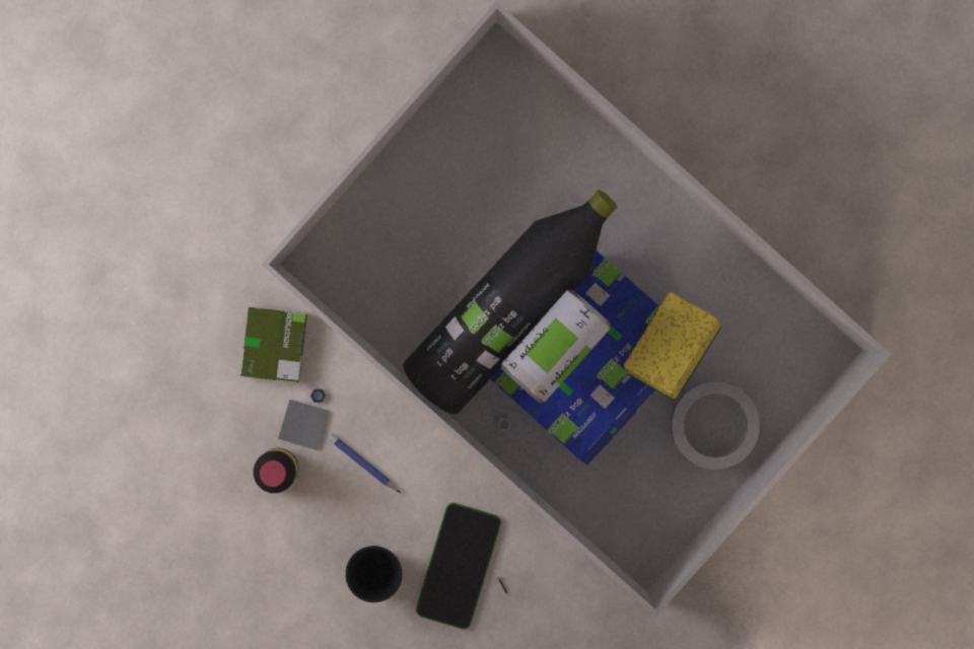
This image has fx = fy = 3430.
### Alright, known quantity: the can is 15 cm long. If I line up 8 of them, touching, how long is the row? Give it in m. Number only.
1.2

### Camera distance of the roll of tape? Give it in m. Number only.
5.06

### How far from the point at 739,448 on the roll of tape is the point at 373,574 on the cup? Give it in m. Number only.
0.58

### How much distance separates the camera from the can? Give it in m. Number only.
4.87

